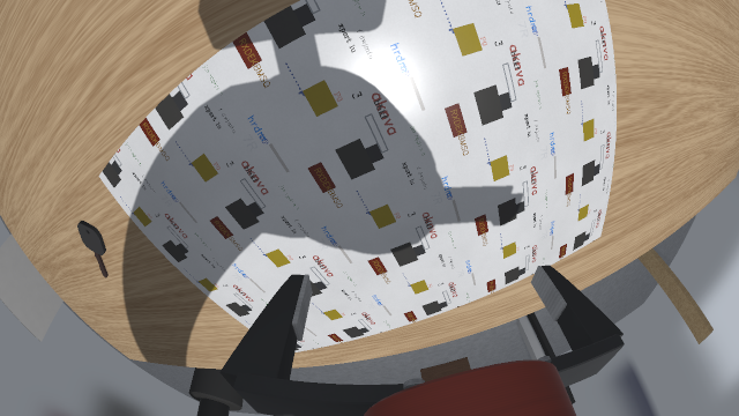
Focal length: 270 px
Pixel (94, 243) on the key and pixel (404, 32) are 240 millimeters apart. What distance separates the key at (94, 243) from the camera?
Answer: 122 millimeters
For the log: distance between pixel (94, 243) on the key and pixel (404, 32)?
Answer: 240 millimeters
